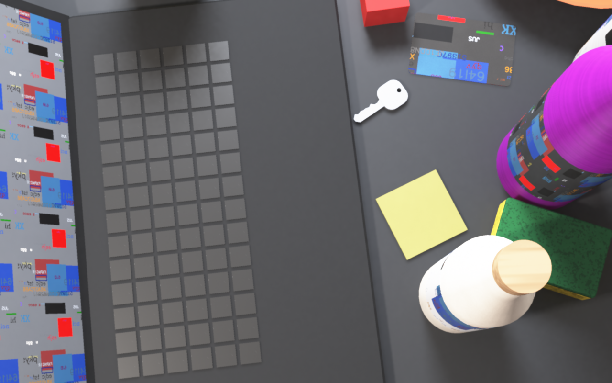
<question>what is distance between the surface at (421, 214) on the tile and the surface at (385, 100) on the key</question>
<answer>10 cm</answer>
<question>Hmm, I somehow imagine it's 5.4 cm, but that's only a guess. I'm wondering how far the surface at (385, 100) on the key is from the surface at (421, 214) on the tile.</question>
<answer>10 cm</answer>
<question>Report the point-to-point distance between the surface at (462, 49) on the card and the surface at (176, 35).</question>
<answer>23.9 cm</answer>
